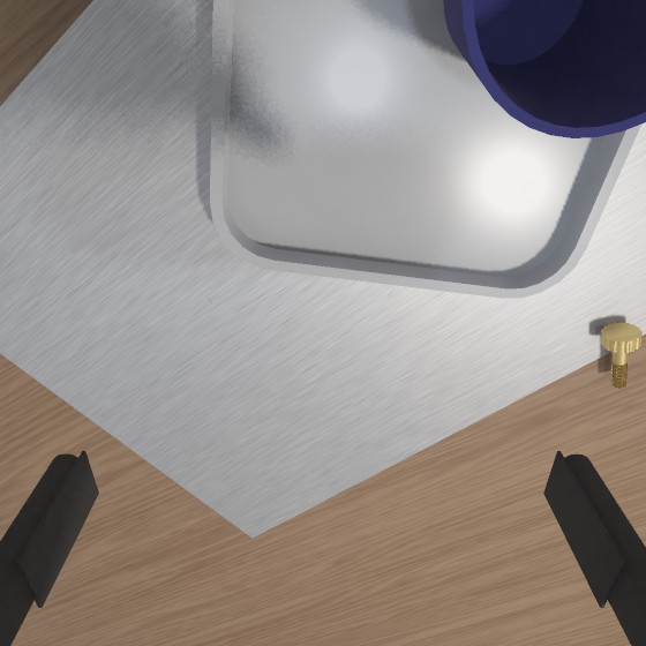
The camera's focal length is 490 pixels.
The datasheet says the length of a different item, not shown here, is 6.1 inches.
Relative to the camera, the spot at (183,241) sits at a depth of 9.8 inches.
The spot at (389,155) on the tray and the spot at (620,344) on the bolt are 6.3 inches apart.
